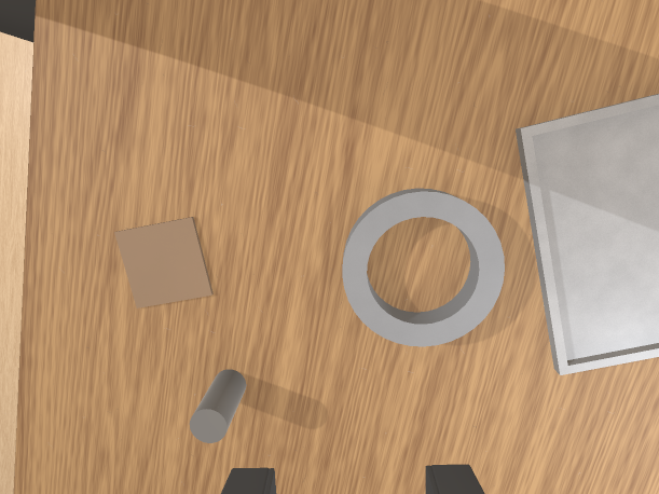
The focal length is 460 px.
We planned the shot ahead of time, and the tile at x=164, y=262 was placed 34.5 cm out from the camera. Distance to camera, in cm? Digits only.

34.5

